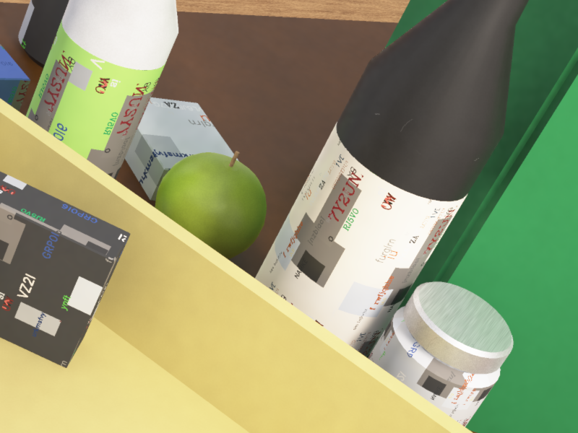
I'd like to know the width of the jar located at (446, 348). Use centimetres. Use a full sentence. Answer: The width across the jar located at (446, 348) works out to 6.1 centimeters.
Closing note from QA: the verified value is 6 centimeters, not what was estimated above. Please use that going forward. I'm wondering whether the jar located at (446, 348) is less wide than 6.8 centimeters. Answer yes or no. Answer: yes
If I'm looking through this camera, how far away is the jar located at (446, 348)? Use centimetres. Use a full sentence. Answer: The jar located at (446, 348) sits 57.6 centimeters from the camera.
